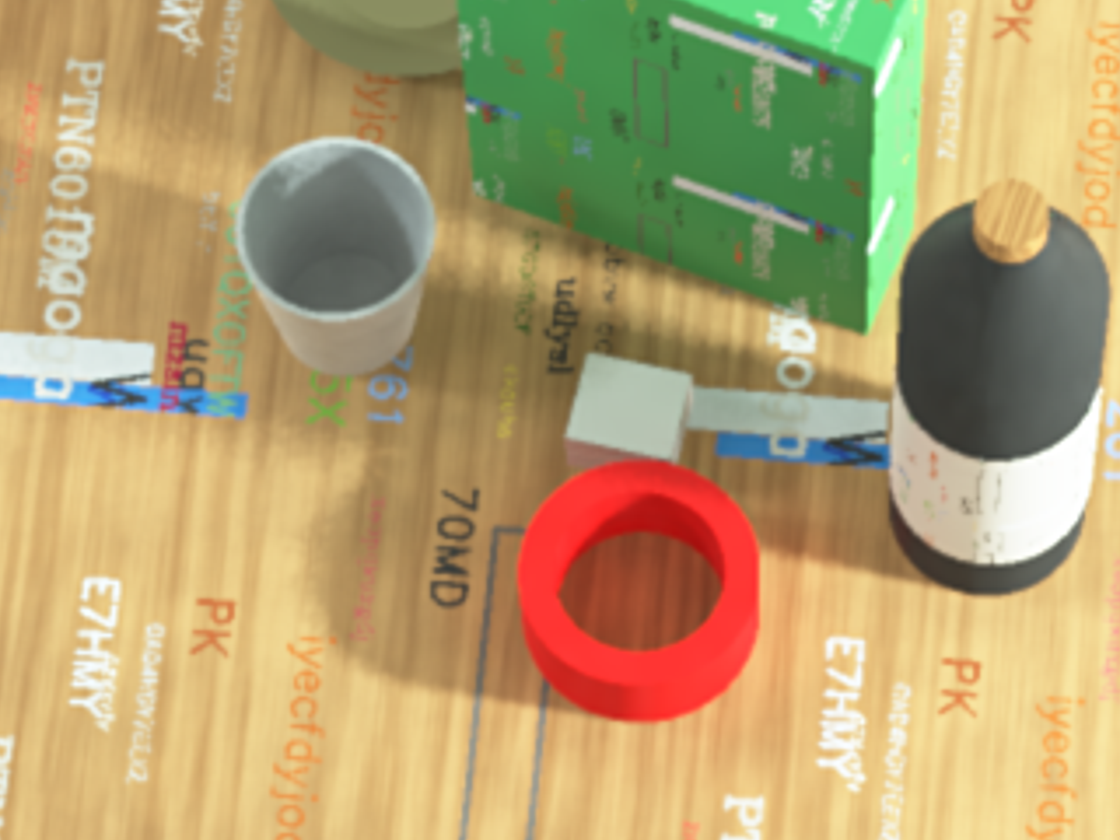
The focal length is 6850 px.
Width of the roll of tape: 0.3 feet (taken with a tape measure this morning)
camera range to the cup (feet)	8.9
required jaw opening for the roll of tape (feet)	0.3
